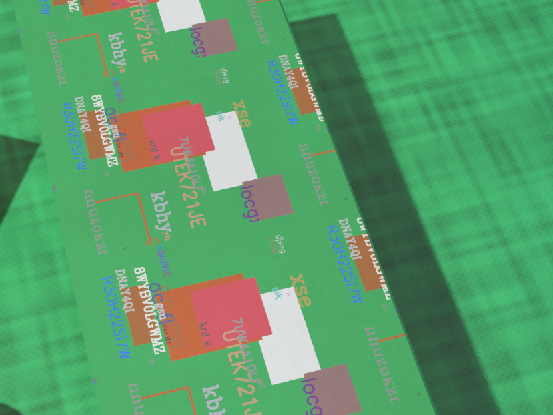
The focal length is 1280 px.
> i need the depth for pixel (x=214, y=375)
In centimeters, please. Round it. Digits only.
31
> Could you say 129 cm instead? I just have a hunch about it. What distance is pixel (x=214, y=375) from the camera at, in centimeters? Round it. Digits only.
31
